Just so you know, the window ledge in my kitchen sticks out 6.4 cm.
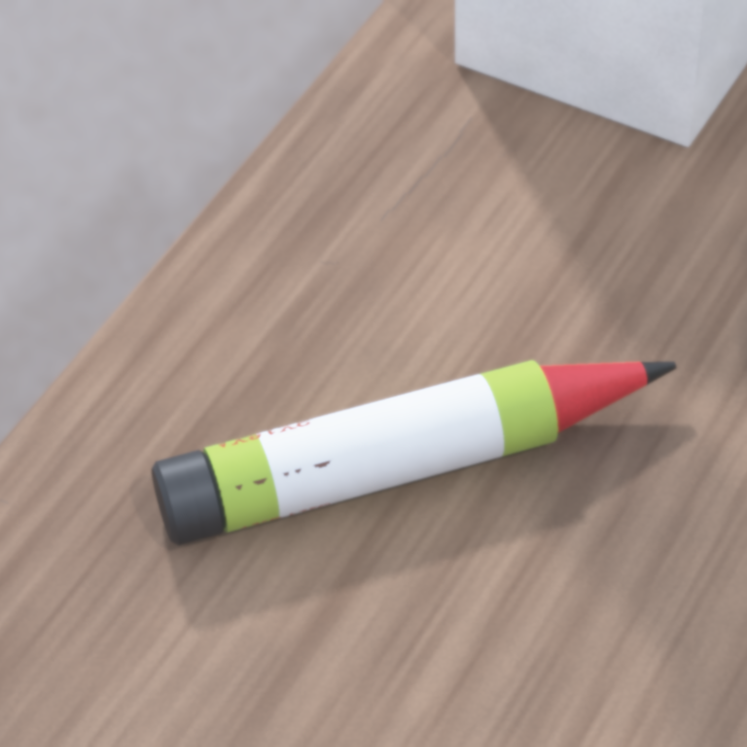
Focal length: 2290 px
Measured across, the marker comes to 1.5 cm.
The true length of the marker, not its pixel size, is 10 cm.
